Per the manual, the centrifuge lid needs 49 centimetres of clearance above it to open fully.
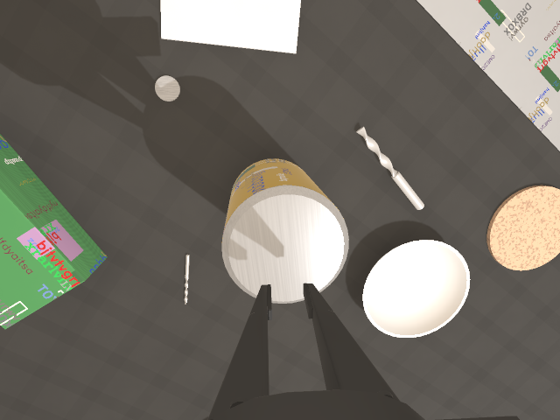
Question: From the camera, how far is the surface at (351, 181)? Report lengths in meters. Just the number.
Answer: 0.291

